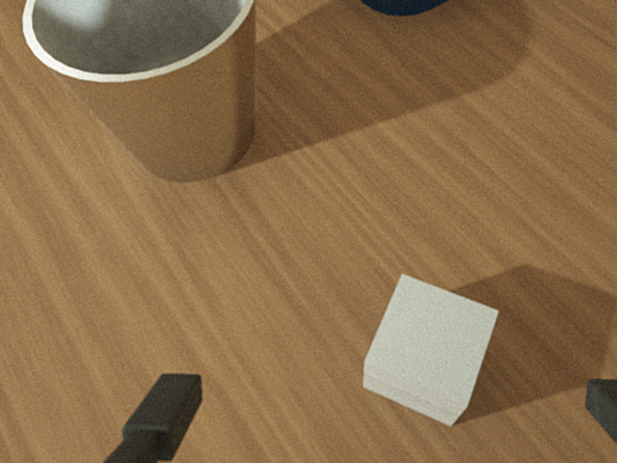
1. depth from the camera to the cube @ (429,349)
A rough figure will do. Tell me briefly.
Close to 18 cm.
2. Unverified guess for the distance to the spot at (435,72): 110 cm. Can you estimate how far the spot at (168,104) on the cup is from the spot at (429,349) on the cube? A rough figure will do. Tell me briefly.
Roughly 12 cm.
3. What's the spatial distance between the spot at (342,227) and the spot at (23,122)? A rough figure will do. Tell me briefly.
Looks like 18 cm.
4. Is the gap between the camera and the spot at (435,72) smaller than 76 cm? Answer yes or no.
Yes
